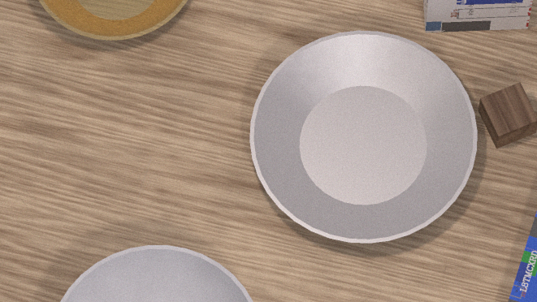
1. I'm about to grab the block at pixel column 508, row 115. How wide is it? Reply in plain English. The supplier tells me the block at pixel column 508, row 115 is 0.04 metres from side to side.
0.04 metres
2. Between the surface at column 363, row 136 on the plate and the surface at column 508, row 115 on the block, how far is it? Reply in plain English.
0.12 metres
